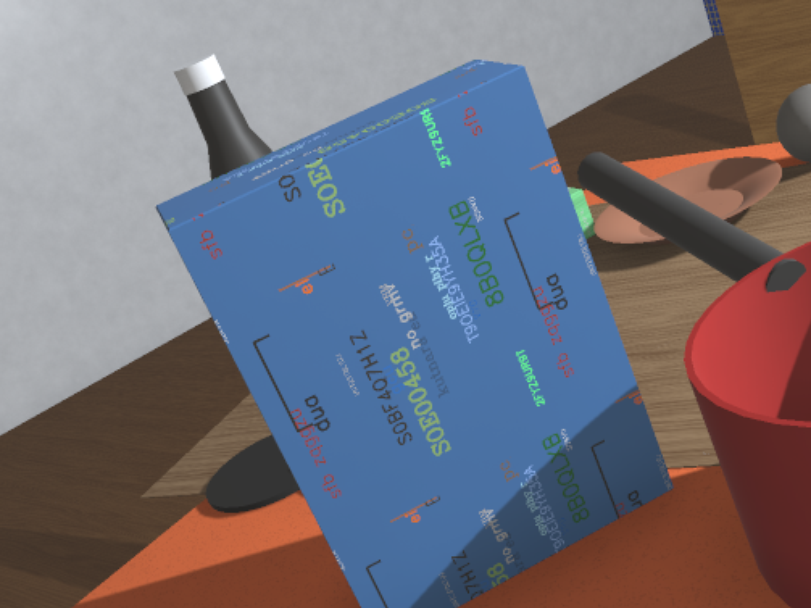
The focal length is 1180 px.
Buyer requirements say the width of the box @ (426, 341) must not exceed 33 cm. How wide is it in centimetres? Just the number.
15.5

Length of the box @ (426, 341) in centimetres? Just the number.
21.8

